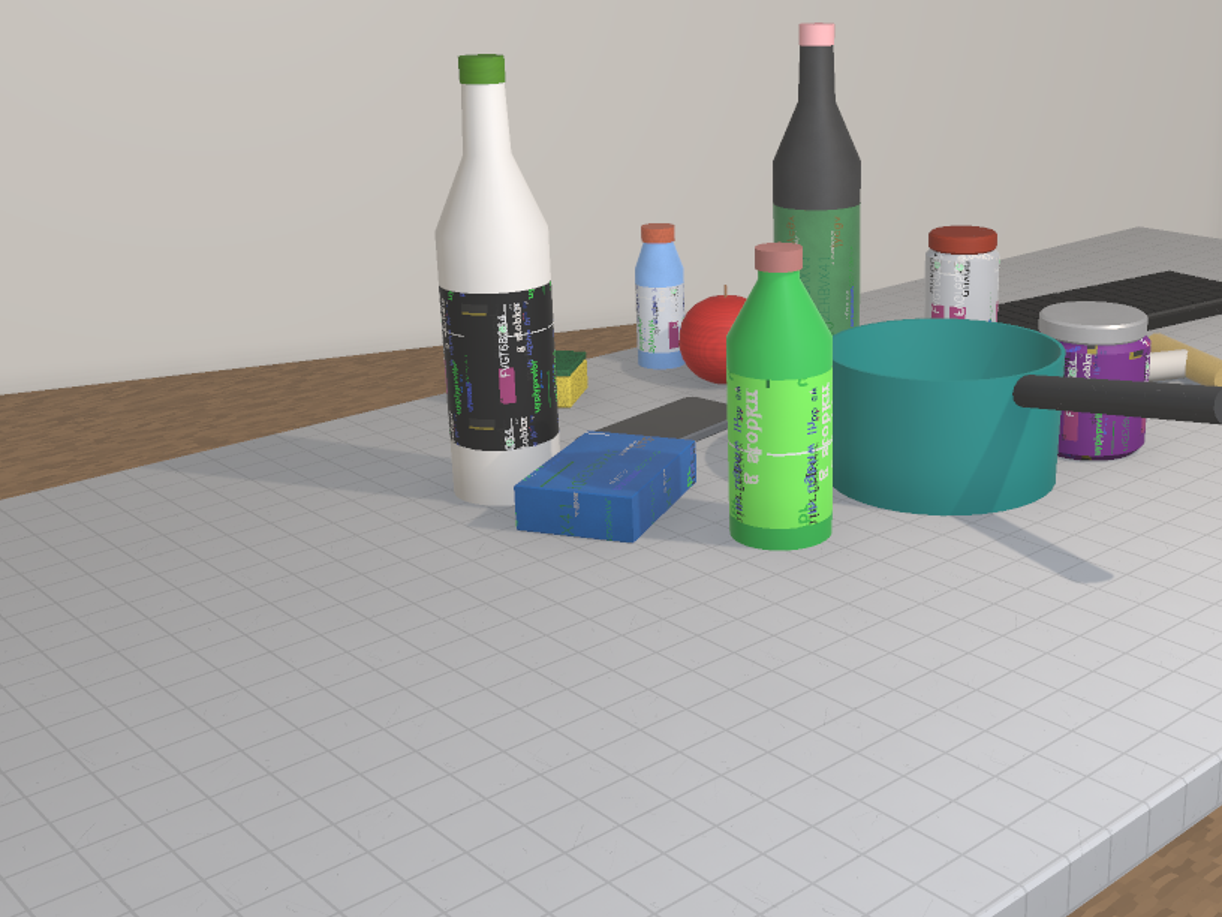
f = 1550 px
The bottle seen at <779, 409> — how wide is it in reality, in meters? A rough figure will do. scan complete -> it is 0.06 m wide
0.06
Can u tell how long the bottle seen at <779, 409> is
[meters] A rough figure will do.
0.18
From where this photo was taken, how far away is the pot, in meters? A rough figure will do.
0.94
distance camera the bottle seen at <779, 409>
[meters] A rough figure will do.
0.88
